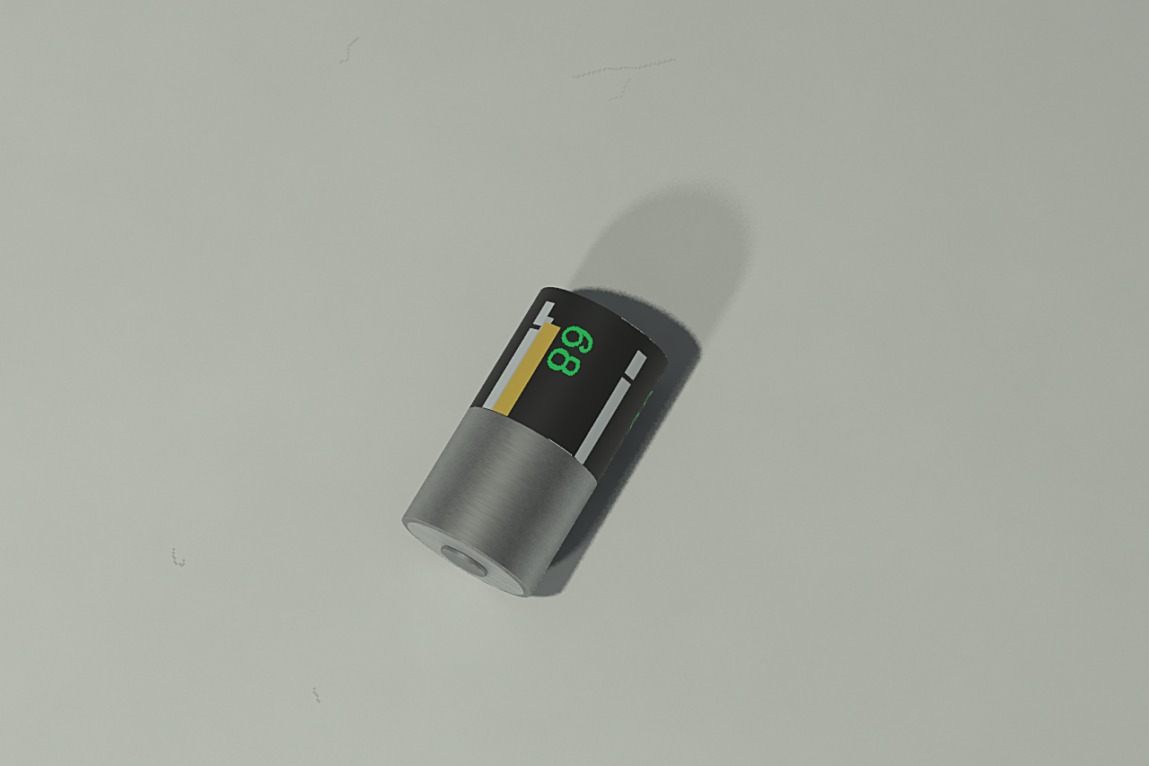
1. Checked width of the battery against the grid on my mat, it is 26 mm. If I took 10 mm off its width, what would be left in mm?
16 mm
